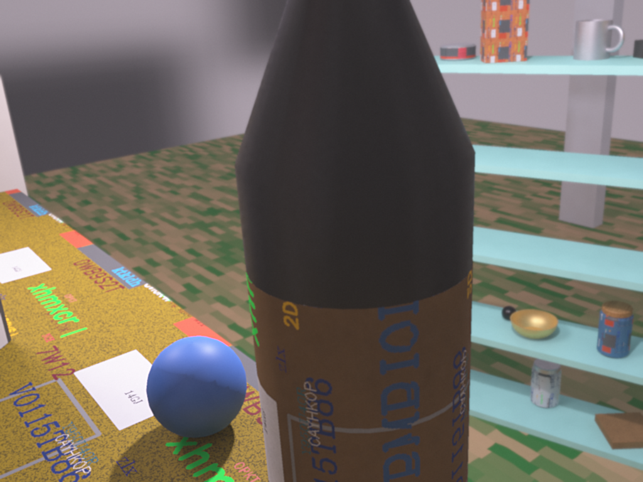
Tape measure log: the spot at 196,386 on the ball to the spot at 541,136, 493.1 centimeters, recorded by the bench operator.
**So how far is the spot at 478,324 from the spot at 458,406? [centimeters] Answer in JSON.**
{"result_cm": 157.5}

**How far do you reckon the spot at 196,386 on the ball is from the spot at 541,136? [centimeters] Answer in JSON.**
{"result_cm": 493.1}

